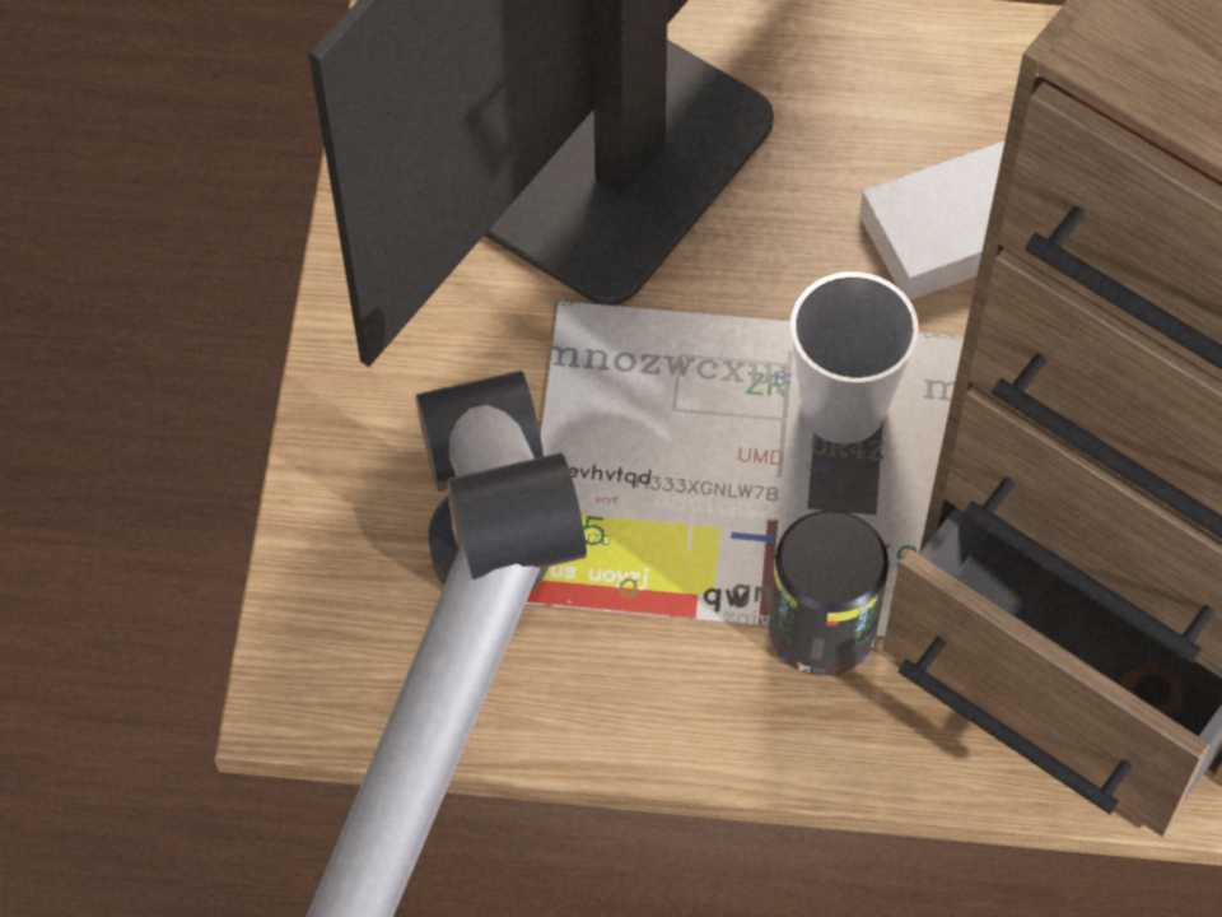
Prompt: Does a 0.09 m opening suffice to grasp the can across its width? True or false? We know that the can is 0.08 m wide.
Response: true

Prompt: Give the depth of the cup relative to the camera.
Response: around 2.26 m

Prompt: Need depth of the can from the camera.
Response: around 2.06 m

